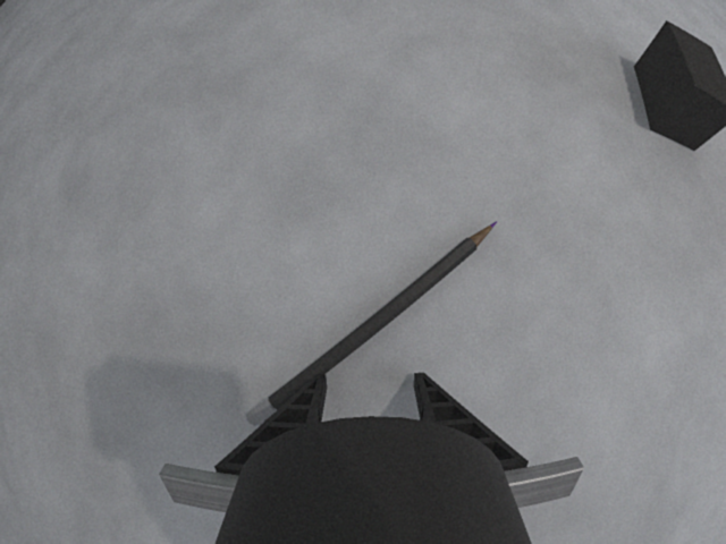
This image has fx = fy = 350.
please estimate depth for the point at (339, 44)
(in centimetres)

19.2

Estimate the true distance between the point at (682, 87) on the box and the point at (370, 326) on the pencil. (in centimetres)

22.5

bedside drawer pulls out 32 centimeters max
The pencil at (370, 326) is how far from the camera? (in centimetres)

14.8

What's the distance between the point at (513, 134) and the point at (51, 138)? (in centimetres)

35.3

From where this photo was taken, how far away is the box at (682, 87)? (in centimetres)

12.6

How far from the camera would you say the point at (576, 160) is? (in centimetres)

16.5

